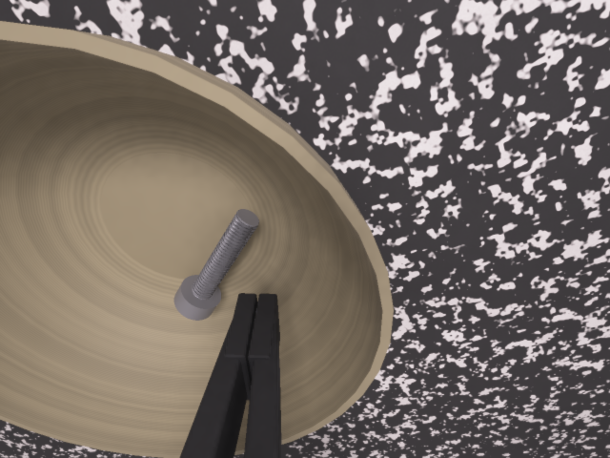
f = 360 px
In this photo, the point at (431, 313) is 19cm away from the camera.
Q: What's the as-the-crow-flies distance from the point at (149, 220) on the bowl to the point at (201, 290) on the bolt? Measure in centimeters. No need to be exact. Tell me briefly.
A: 4cm
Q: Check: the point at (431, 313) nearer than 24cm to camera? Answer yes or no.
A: yes
